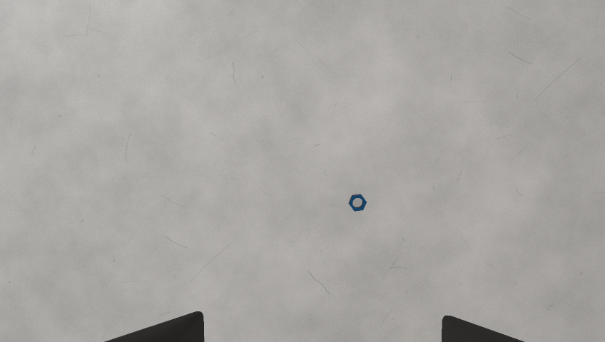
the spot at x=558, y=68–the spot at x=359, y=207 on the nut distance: 147 millimeters.
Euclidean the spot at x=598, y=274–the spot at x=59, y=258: 345 millimeters.
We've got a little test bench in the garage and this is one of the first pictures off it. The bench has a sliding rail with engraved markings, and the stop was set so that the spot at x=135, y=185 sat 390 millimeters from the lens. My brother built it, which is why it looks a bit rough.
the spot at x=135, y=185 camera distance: 390 millimeters.
